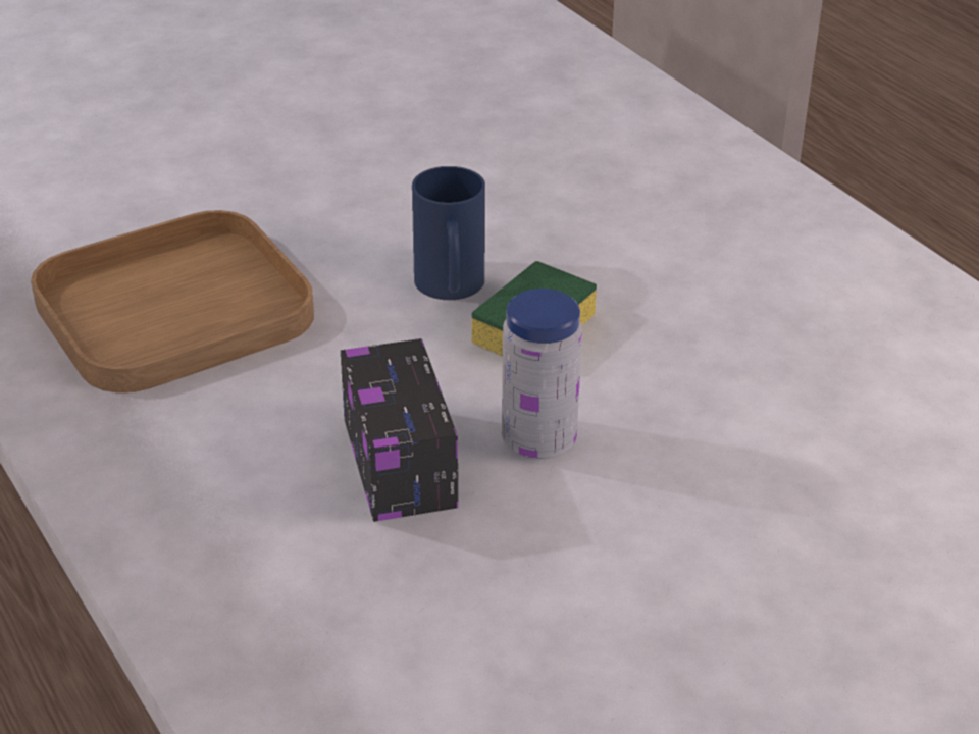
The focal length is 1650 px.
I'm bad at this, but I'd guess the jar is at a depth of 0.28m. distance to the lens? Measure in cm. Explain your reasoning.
Real size ≈ 6.2 cm
Opposite edges: (503, 372), (579, 374)
Size in pixels = sqrt((579 - 503)^2 + (374 - 372)^2) = 76 px
Depth = focal length * real size / size in pixels = 1650 * 6.2 / 76 = 134.6 cm
